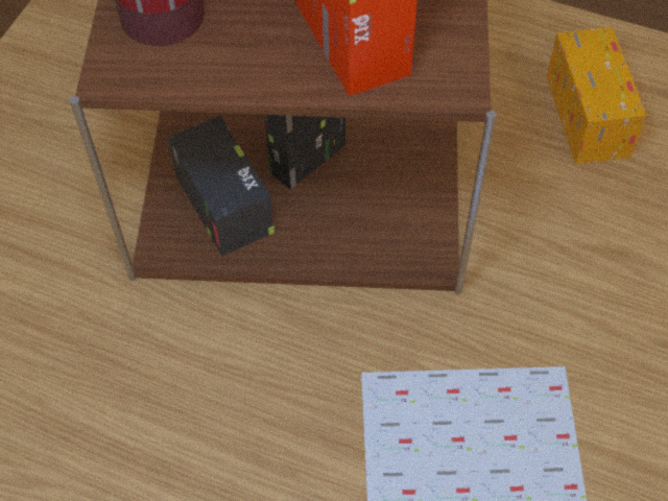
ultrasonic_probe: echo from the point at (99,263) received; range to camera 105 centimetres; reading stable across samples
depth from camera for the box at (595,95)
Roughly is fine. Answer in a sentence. Relative to the camera, the box at (595,95) sits at a depth of 107 centimetres.
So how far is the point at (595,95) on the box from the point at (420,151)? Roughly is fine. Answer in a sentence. The segment joining the point at (595,95) on the box and the point at (420,151) has a length of 19 centimetres.
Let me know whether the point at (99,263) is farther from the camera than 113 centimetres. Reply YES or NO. NO
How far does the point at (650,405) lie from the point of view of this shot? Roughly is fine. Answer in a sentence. Seen from the camera, the point at (650,405) lies at a depth of 96 centimetres.
